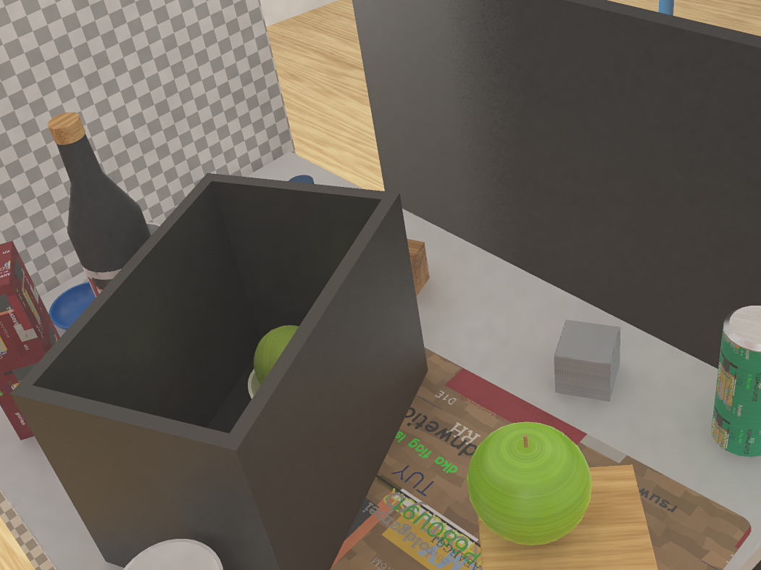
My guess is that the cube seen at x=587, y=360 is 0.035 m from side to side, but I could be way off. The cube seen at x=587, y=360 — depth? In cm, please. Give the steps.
Physical span ≈ 6.1 cm
Edge pixels: (554, 355), (619, 364)
Apparent span = √((619 − 554)² + (364 − 355)²) = 66 px
Focal length ≈ 930 px
Distance from the camera = focal length × physical span / apparent span = 930 × 6.1 / 66 = 86.0 cm
